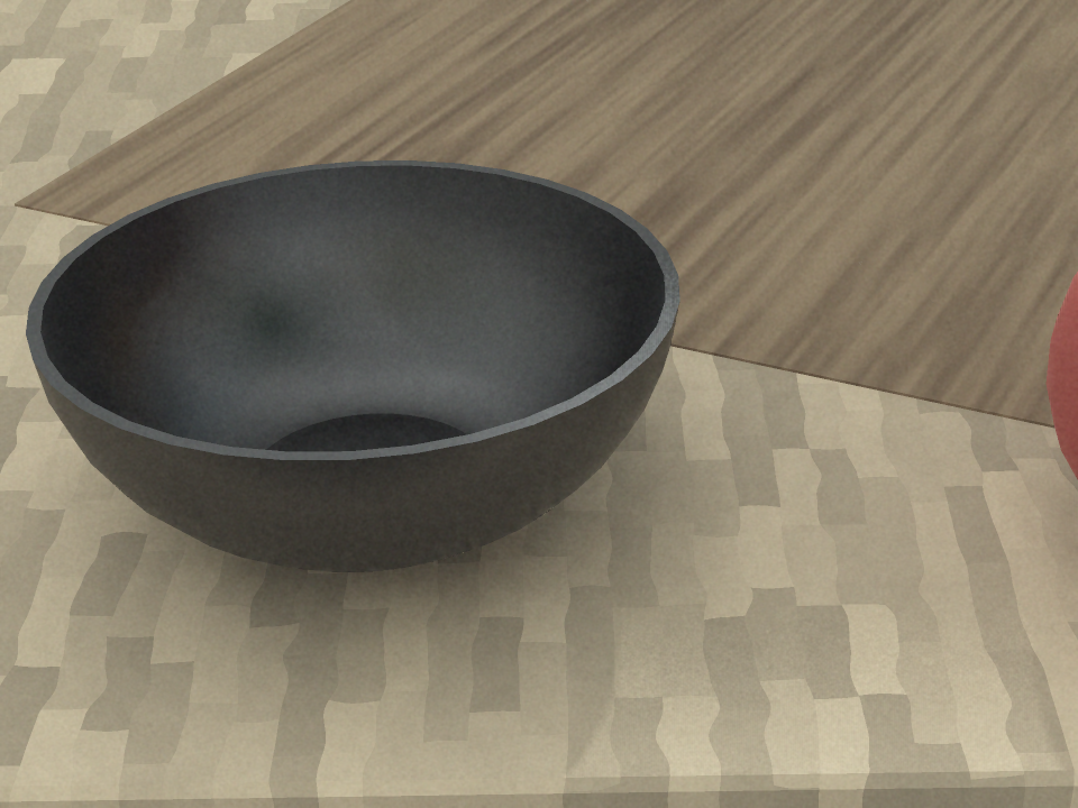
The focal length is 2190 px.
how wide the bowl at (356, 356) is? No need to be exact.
0.12 m
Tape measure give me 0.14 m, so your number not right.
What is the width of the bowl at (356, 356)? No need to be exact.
0.14 m
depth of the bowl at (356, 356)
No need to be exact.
0.58 m
